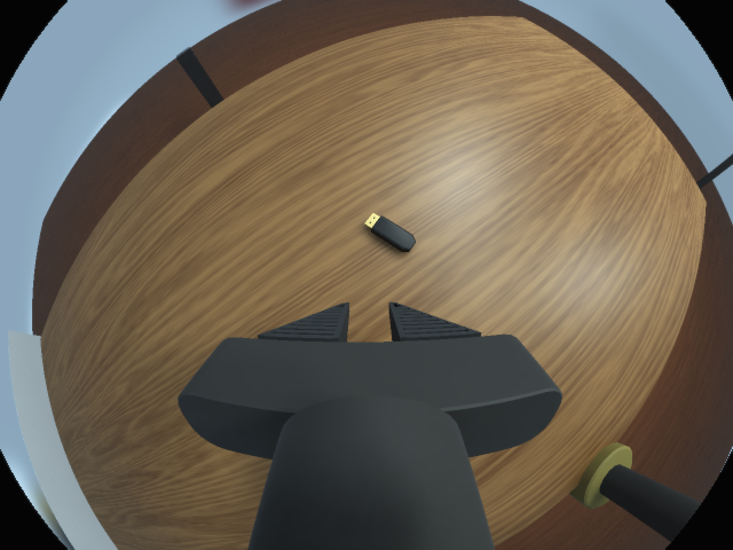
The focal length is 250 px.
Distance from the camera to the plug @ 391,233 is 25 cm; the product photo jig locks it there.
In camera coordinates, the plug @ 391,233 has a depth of 25 cm.
